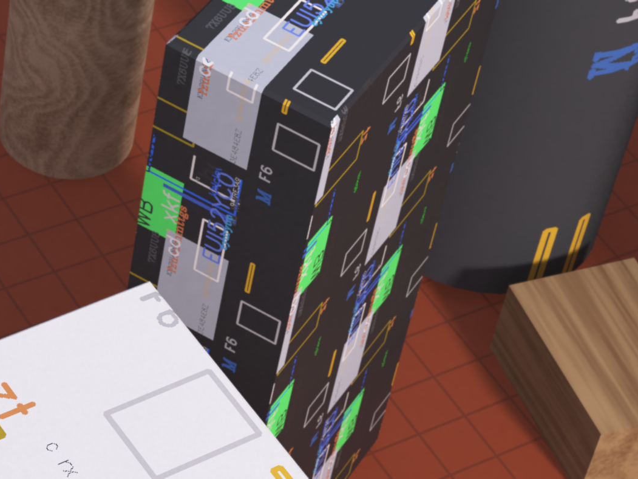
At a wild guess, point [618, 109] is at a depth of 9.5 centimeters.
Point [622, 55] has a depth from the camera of 65.6 centimeters.
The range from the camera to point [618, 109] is 67.4 centimeters.
